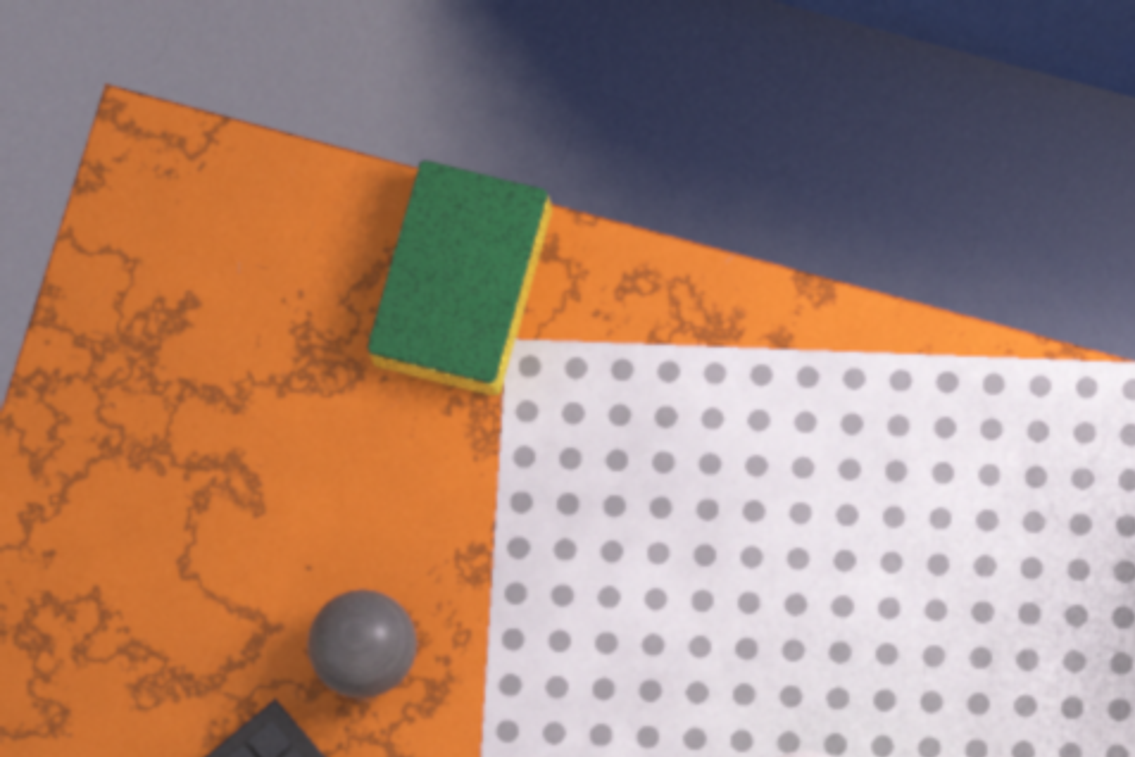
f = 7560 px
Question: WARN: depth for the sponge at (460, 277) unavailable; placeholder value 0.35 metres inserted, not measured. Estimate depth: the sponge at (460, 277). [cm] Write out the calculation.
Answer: Real span ≈ 11.2 cm
Opposite edges: (431, 378), (488, 176)
Span in the image = √((488 − 431)² + (378 − 176)²) = 210 px
Depth = focal length × real span / span in the image = 7560 × 11.2 / 210 = 403.2 cm
